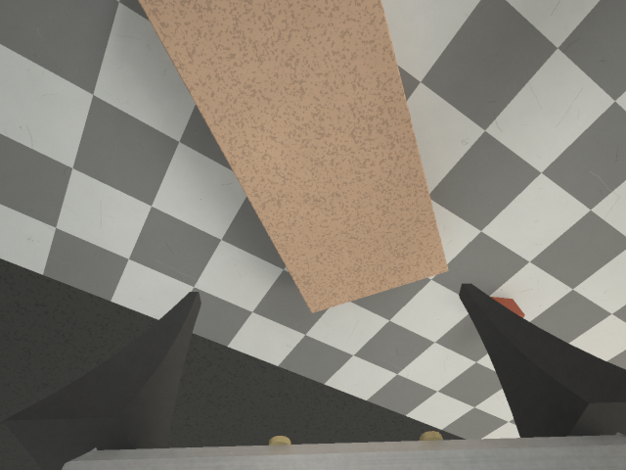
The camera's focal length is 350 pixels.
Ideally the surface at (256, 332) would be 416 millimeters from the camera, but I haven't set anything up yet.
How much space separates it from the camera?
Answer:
339 millimeters
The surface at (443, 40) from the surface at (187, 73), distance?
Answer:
153 millimeters
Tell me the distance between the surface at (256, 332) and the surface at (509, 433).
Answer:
357 millimeters
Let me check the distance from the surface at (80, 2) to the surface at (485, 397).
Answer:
506 millimeters
